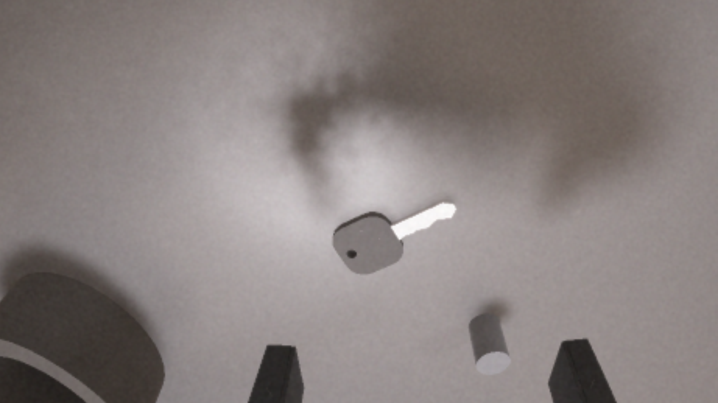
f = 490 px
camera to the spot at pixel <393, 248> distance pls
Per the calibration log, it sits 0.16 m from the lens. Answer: 0.16 m
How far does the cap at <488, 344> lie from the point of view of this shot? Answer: Approximately 0.164 m
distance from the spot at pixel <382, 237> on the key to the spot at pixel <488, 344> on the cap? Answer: Approximately 0.055 m
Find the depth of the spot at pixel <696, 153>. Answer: Approximately 0.141 m
